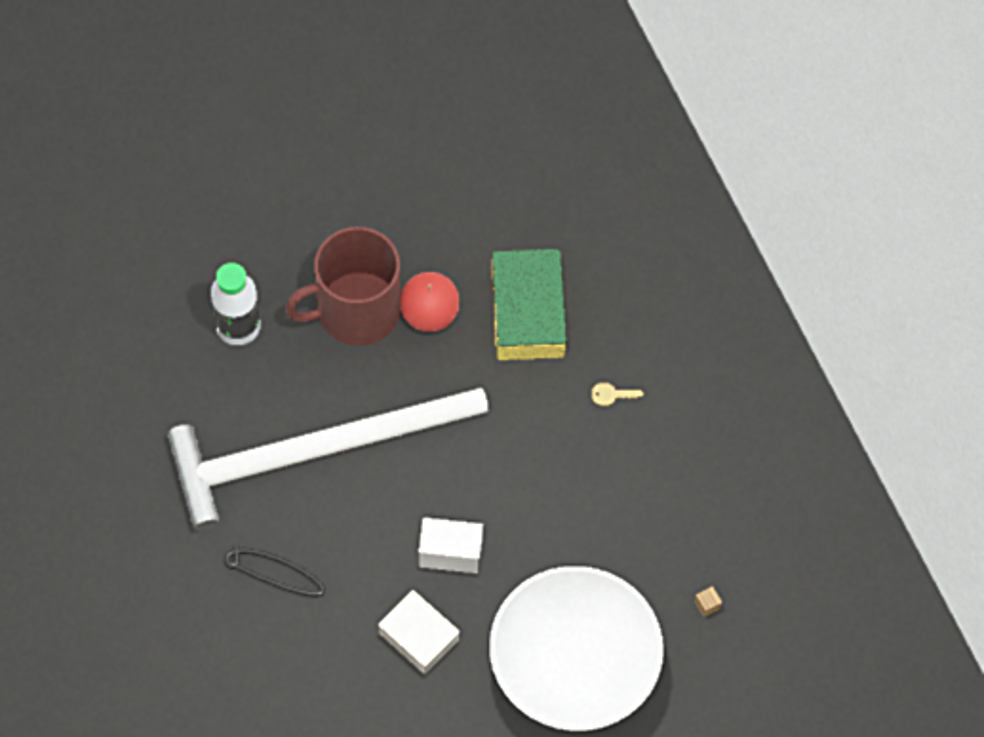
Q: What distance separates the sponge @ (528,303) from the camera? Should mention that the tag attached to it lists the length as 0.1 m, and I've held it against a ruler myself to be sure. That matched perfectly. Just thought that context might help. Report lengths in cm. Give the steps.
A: Actual size ~ 10.0 cm (from the question)
Endpoints: (526, 250), (531, 356)
Size in the image = sqrt((531 - 526)**2 + (356 - 250)**2) = 106 px
Focal length ~ 2800 px
Depth = focal length * actual size / size in the image = 2800 * 10.0 / 106 = 264.2 cm
